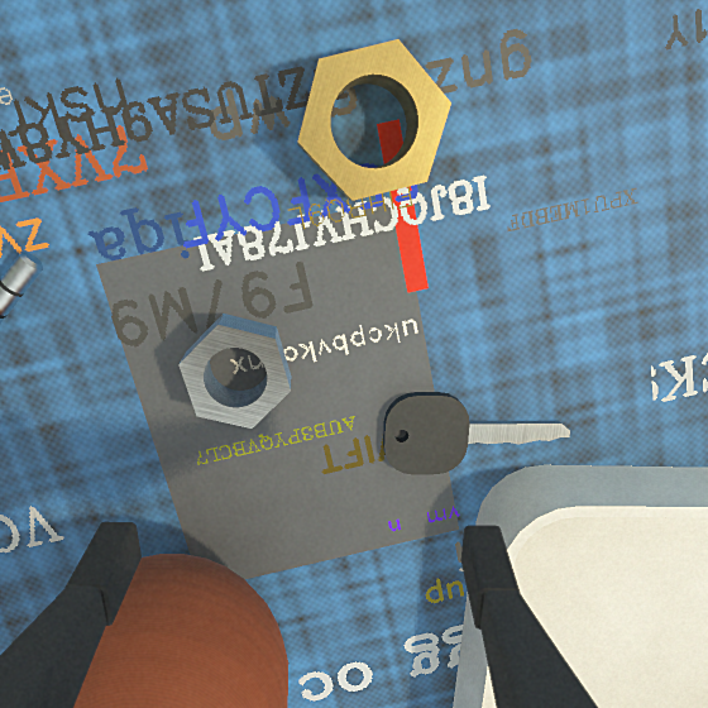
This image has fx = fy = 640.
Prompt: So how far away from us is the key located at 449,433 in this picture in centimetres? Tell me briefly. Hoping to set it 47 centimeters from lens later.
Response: I'd say 18.7 centimeters.

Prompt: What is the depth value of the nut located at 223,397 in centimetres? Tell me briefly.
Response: I'd estimate 17.2 centimeters.

